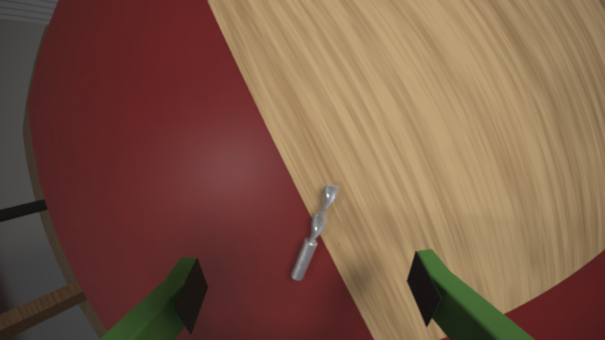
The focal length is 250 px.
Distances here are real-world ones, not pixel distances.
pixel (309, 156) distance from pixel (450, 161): 8.7 centimeters.
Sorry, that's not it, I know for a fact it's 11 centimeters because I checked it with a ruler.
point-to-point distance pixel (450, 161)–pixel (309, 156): 11 centimeters.
